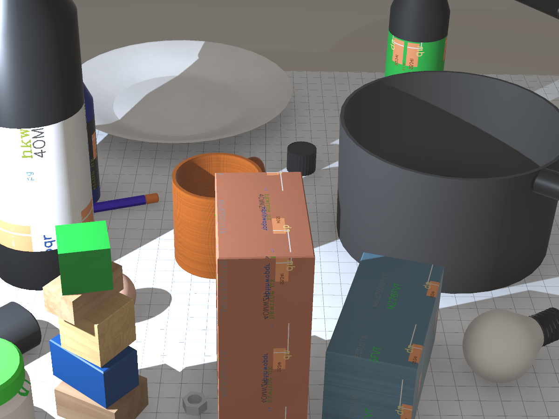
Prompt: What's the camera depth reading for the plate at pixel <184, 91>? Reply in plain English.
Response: The range from the camera to the plate at pixel <184, 91> is 123.4 cm.

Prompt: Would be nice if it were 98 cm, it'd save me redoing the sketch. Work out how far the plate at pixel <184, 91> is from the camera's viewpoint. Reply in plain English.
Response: The scene depth at the plate at pixel <184, 91> is 123.4 cm.

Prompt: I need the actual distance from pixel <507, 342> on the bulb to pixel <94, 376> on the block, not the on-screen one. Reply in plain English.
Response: Going straight from pixel <507, 342> on the bulb to pixel <94, 376> on the block covers 30.1 cm.

